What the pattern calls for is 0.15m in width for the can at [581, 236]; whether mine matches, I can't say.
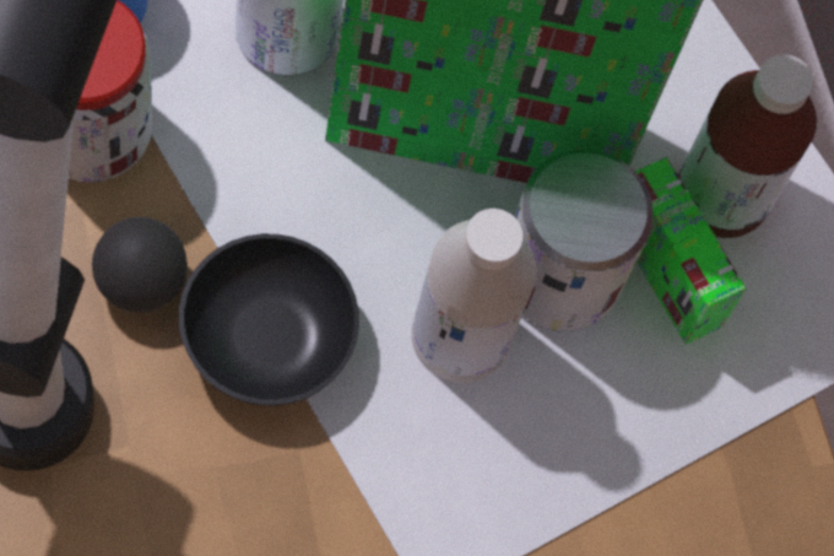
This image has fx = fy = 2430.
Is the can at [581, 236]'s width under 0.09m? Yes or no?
Yes.

